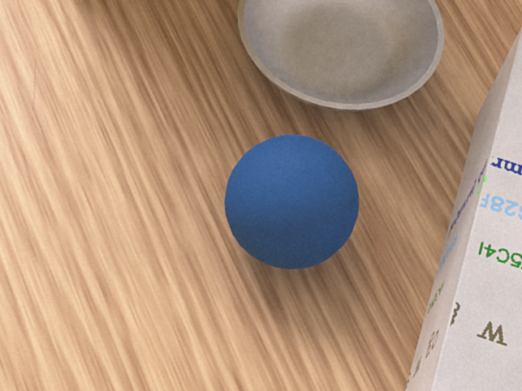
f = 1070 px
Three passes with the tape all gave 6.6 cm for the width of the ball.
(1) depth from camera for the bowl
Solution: ~62.3 cm.
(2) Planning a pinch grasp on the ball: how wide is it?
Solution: 6.6 cm.
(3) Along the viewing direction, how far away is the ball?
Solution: ~50.4 cm.
